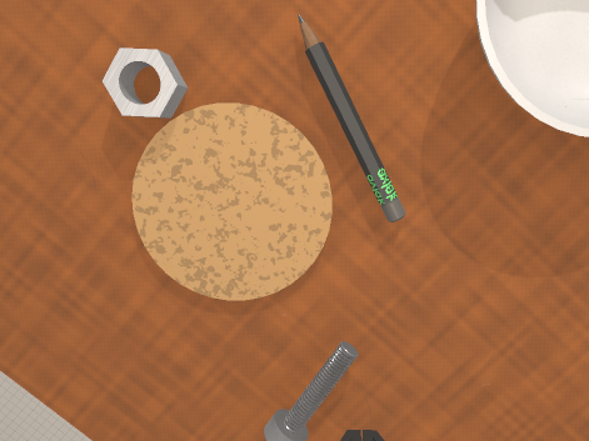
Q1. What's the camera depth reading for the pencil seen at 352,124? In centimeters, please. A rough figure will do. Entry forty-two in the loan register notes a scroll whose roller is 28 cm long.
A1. 18 cm.

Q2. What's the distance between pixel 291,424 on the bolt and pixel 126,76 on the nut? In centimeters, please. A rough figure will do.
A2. 17 cm.

